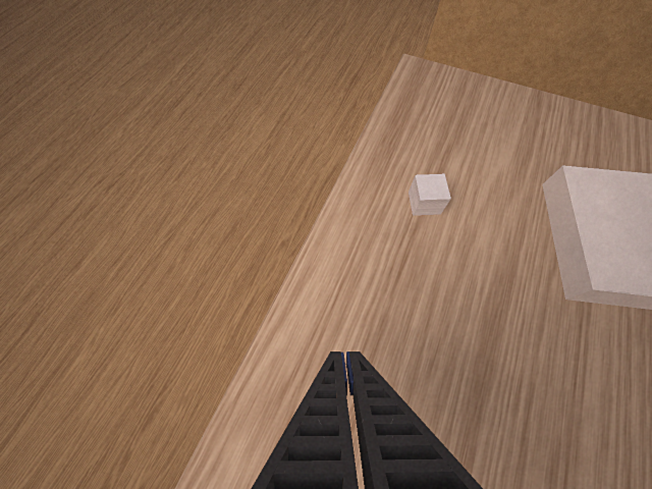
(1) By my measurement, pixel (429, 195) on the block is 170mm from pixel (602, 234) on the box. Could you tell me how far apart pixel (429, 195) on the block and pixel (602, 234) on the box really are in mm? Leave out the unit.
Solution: 170
